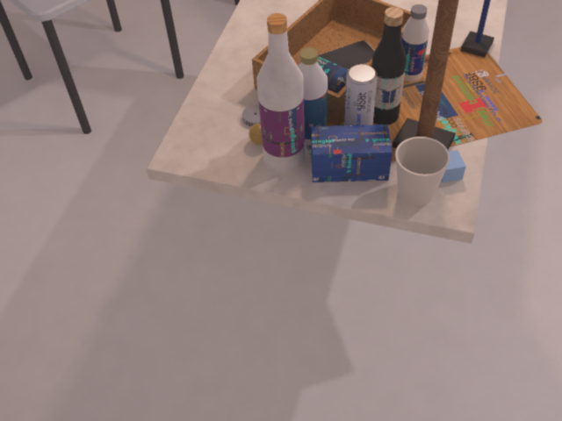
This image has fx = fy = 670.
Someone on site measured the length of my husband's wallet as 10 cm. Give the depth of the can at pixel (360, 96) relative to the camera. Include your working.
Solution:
Actual size ≈ 10.9 cm
Opposite edges: (359, 124), (362, 65)
Apparent size = √((362 − 359)² + (124 − 65)²) = 59 px
Depth = focal length × actual size / apparent size = 670 × 10.9 / 59 = 123.8 cm
